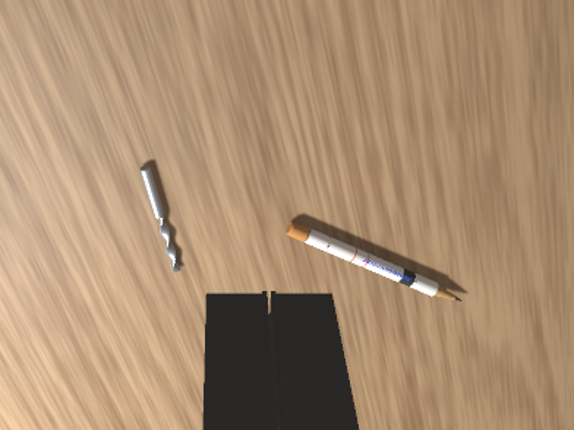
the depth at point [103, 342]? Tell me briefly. It's 18in away.
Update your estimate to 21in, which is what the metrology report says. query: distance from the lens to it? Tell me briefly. The stated value is 21in.
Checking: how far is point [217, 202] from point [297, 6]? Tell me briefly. I get 6in.
